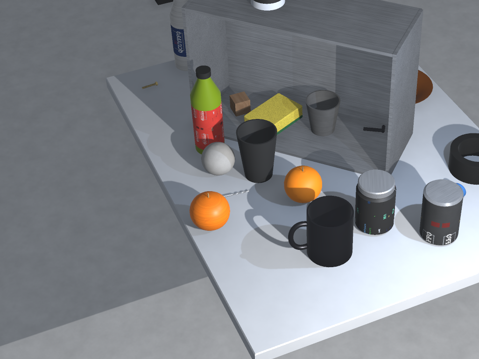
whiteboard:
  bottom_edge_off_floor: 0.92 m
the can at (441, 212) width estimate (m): 0.07
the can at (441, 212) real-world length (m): 0.13
